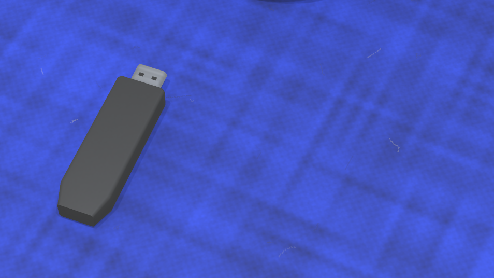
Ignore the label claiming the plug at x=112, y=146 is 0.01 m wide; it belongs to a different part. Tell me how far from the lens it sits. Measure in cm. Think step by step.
Actual span ~ 1.4 cm
Edges: (88, 131), (138, 156)
Apparent span = sqrt((138 - 88)**2 + (156 - 131)**2) = 56 px
Focal length ~ 1260 px
Depth = focal length * actual span / apparent span = 1260 * 1.4 / 56 = 31.5 cm
